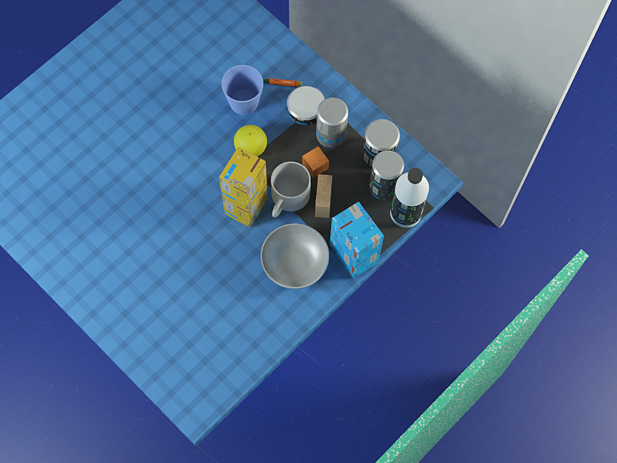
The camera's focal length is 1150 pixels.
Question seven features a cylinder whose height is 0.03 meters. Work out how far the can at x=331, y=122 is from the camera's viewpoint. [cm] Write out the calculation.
Physical size: about 6.3 cm
Endpoints: (317, 122), (347, 123)
Apparent size = sqrt((347 - 317)^2 + (123 - 122)^2) = 30 px
Depth = focal length * physical size / apparent size = 1150 * 6.3 / 30 = 241.5 cm
